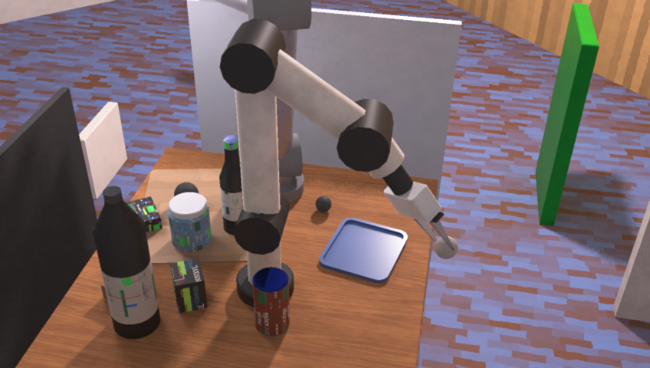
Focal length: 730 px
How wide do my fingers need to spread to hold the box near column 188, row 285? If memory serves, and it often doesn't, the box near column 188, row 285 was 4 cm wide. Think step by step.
Distance from the camera ≈ 137.9 cm
Endpoints: (174, 288), (204, 282)
Apparent span = √((204 - 174)² + (288 - 282)²) = 31 px
Actual span = distance from the camera · apparent span / focal length = 137.9 · 31 / 730 = 5.9 cm
